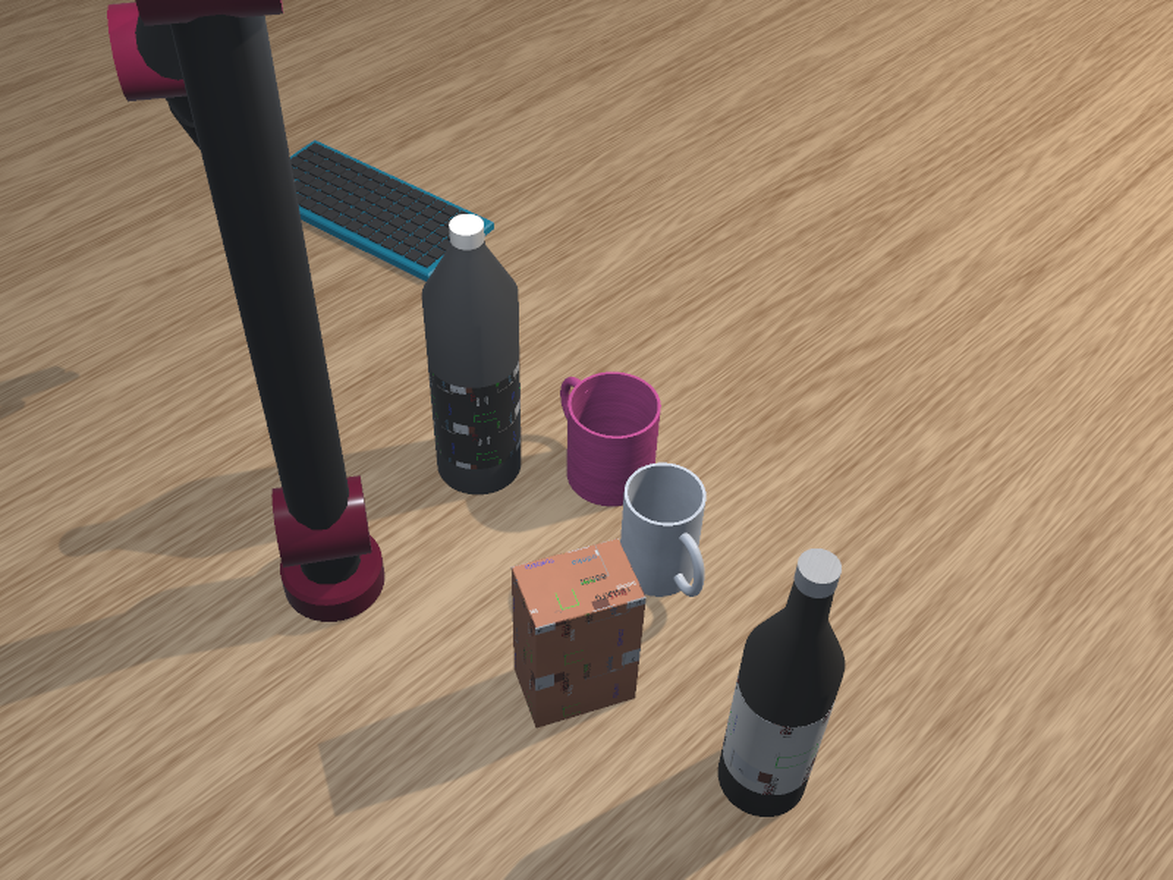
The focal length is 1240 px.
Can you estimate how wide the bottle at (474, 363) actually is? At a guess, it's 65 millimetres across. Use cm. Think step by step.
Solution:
Distance from the camera ~ 115.3 cm
Opposite edges: (426, 355), (517, 353)
Size in pixels = sqrt((517 - 426)**2 + (355 - 353)**2) = 91 px
True size = distance from the camera * size in pixels / focal length = 115.3 * 91 / 1240 = 8.5 cm
